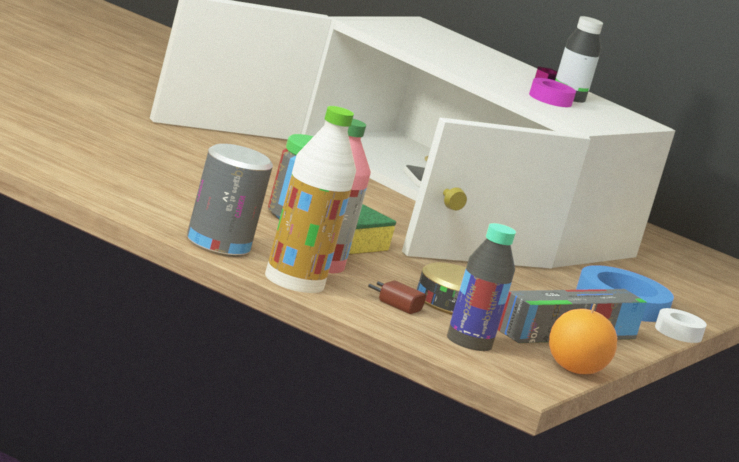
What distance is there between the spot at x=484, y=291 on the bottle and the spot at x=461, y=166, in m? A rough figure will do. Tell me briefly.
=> ~0.3 metres
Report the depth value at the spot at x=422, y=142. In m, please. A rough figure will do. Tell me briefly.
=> Its depth is about 3.6 metres.
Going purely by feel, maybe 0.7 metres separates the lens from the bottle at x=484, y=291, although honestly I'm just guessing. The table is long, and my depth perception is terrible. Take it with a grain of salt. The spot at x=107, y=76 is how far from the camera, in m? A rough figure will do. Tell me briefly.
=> Roughly 3.6 metres.
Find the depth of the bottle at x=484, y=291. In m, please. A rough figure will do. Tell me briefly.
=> 2.9 metres, roughly.
